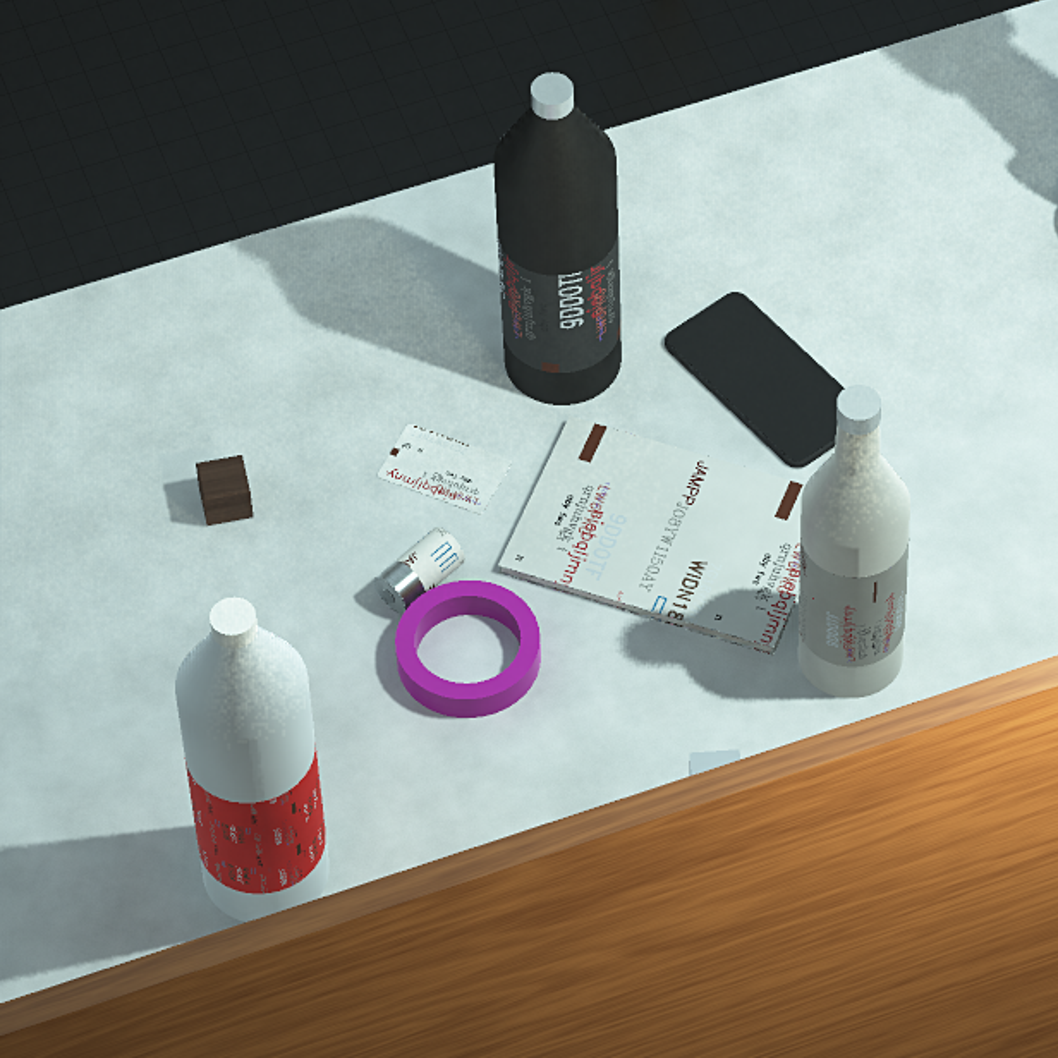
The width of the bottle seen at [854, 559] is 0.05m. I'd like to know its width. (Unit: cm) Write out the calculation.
Actual size = 5.0 cm (as stated)
So the width is 5.0 cm.
